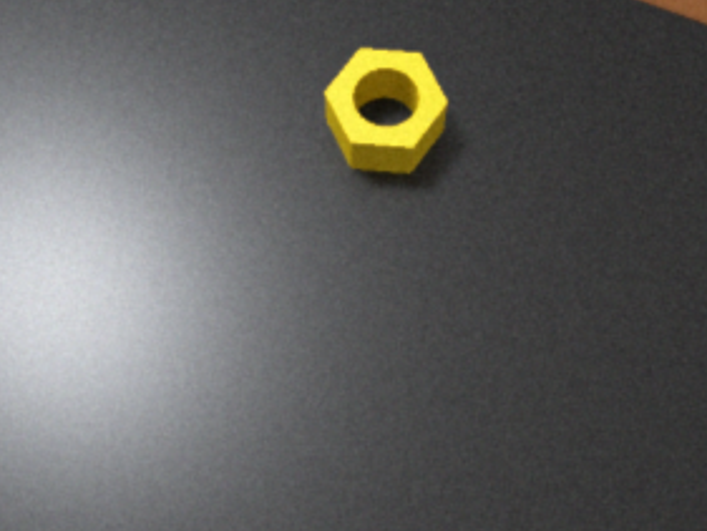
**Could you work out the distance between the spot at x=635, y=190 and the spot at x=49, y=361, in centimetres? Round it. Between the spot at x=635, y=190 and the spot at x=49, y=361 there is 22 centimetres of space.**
22 centimetres

